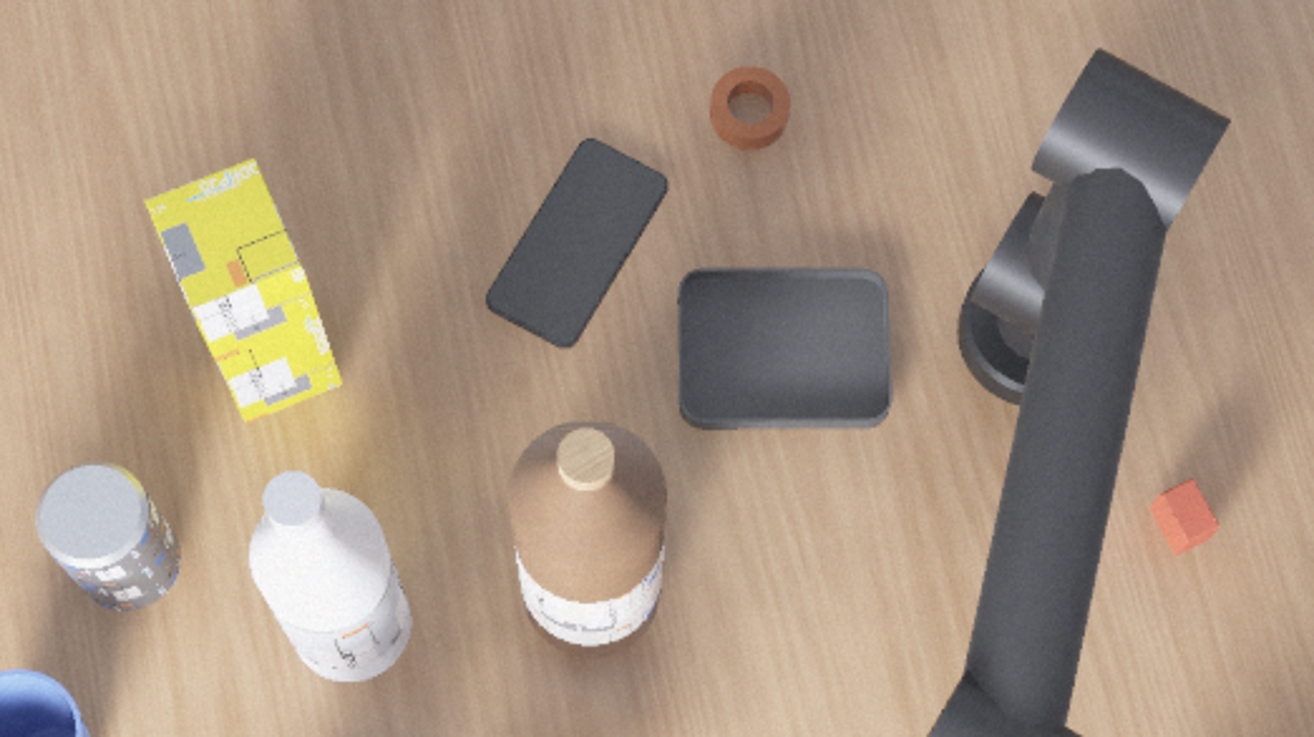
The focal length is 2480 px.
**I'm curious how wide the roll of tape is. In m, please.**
0.05 meters

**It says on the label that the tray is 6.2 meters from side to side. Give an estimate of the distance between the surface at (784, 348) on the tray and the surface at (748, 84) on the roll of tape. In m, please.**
0.19 meters

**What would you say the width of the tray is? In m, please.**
Roughly 0.14 meters. The 6.2 meters figure must have the wrong number or unit.

